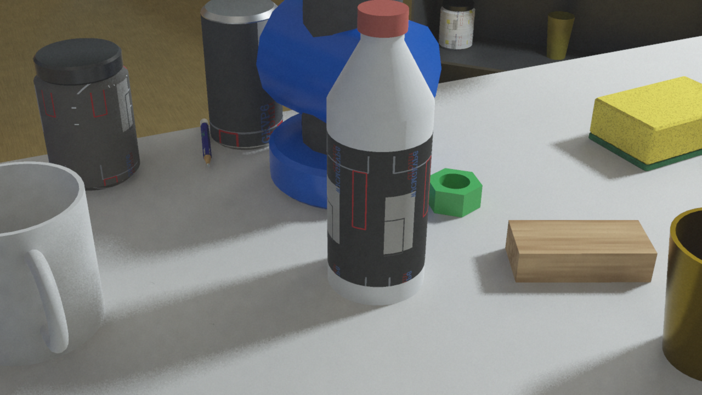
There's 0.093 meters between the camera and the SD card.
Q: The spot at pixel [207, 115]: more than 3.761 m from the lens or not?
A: no
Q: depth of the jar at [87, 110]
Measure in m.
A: It's 0.654 m away.
